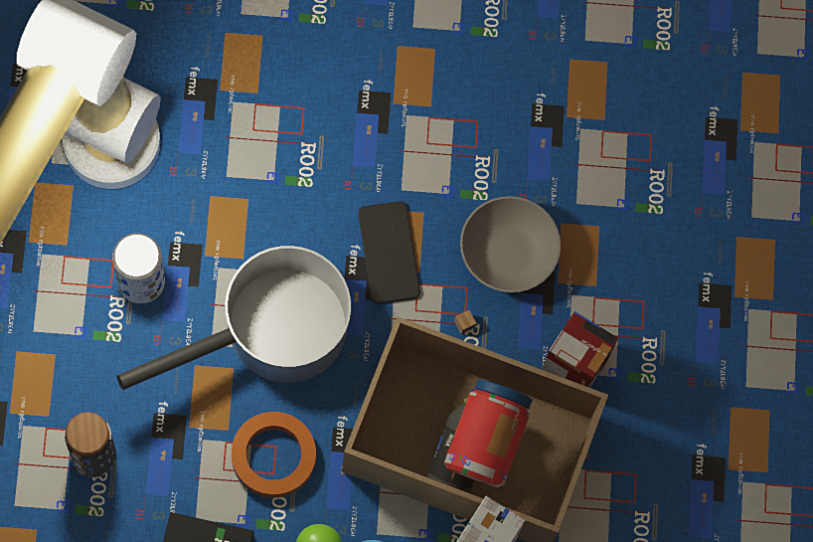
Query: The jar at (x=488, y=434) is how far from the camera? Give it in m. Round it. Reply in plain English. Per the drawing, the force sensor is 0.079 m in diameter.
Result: Roughly 3.3 m.
